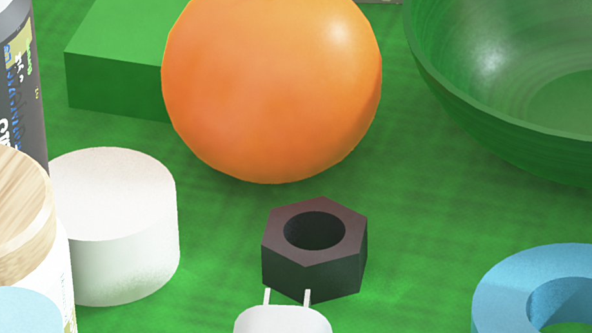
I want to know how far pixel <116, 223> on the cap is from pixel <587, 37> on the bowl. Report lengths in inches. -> About 8.2 in.
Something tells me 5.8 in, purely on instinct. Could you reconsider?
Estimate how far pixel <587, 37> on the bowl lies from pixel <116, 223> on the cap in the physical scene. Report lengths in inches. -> About 8.2 in.
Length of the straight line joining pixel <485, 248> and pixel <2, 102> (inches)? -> About 7.5 in.
